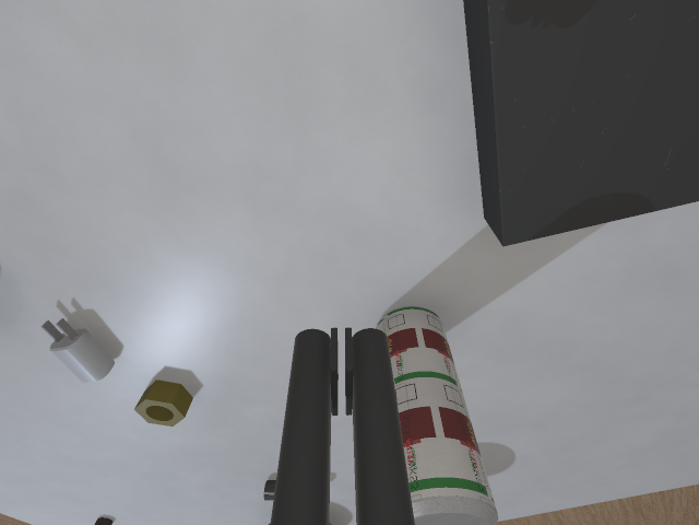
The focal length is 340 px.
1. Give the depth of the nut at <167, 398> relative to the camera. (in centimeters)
30.6 cm
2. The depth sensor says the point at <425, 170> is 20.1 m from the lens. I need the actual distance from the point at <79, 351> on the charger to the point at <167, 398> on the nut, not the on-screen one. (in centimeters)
8 cm
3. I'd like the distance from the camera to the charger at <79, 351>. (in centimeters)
26.8 cm
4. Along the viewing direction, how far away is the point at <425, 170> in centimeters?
It looks closer to 20.1 cm, so I'd double-check that 20.1 m.
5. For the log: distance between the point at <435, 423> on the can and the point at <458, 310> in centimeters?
10.3 cm
